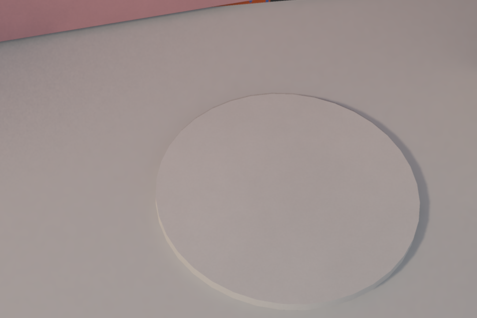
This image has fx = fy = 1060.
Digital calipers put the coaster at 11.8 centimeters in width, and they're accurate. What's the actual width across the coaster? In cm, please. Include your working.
Real size = 11.8 cm (given)
Answer: 11.8 cm
